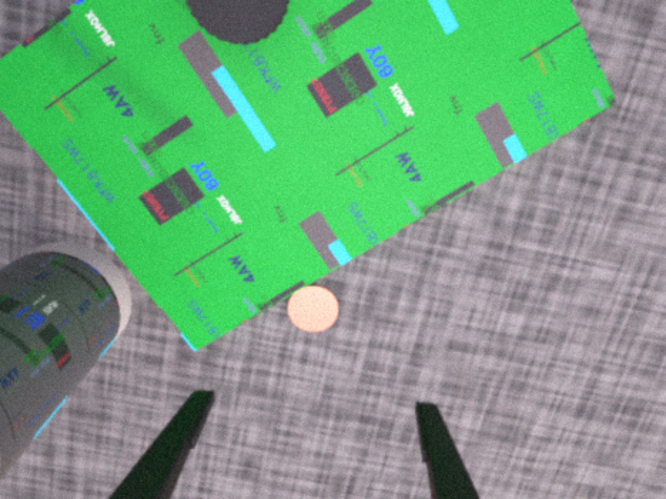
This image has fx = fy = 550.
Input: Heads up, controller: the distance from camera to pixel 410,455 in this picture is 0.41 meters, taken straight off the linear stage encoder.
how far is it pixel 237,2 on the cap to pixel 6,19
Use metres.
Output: 0.142 meters.
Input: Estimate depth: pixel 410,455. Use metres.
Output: 0.41 meters.
